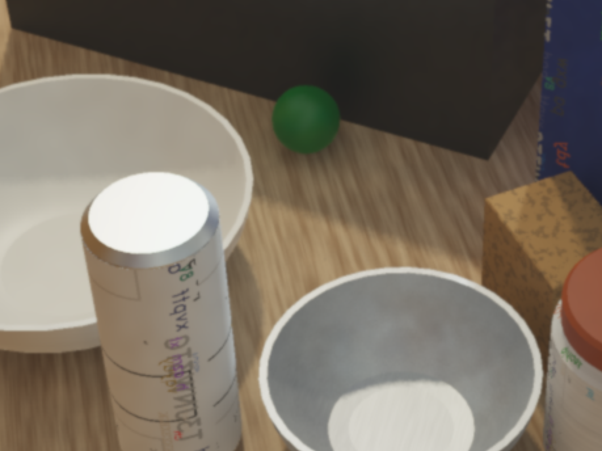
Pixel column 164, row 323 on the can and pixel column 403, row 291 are 5 inches apart.
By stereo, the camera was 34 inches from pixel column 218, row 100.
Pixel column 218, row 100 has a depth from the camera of 34 inches.
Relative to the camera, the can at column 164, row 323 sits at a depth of 24 inches.
